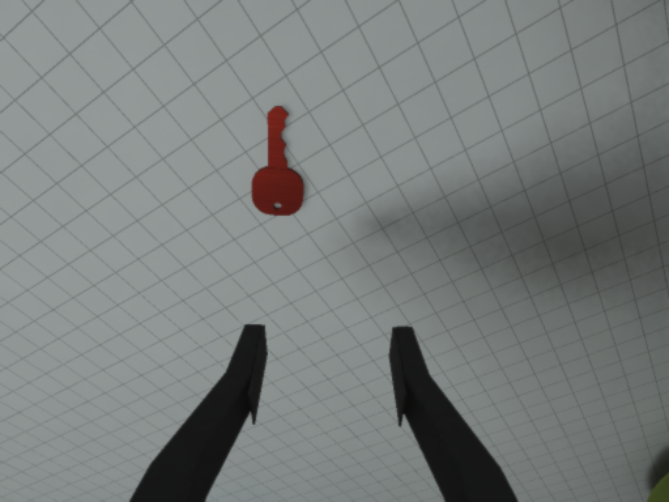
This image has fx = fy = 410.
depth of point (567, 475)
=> 34.7 cm
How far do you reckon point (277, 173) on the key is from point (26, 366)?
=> 21.7 cm
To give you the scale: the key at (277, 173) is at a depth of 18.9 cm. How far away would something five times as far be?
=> 94.5 cm
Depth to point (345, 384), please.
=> 27.9 cm
